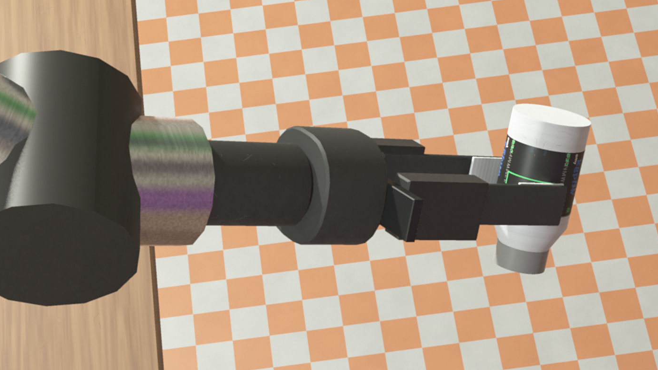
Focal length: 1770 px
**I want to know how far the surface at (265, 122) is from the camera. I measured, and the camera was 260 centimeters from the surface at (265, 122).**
260 centimeters

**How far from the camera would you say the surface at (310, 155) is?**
91.1 centimeters

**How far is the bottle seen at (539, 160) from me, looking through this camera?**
97.7 centimeters

